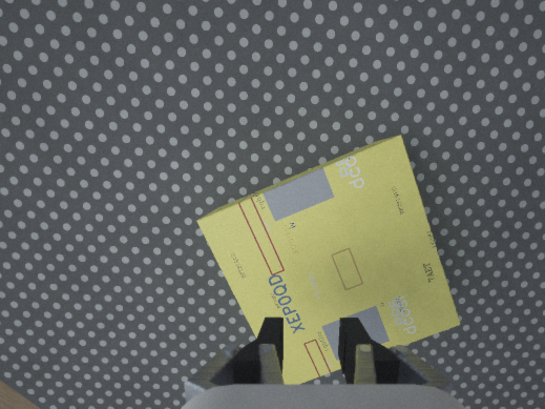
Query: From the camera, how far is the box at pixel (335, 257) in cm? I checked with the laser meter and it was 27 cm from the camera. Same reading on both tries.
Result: 27 cm
